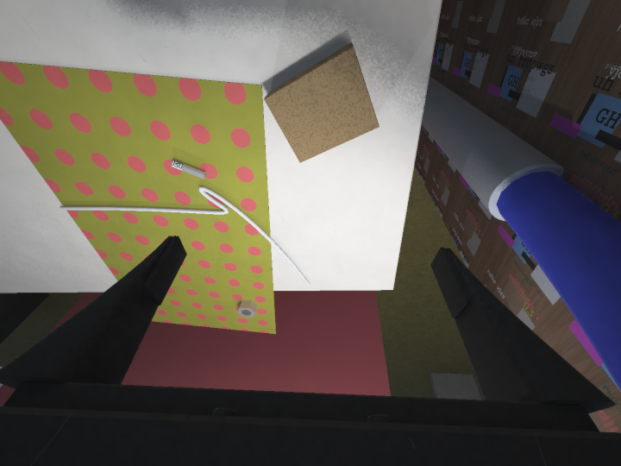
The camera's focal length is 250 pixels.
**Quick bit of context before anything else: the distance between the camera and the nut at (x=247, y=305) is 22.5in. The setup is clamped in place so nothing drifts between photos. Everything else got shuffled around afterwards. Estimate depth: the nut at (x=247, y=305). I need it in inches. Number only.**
22.5

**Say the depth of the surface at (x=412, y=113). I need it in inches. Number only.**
11.6

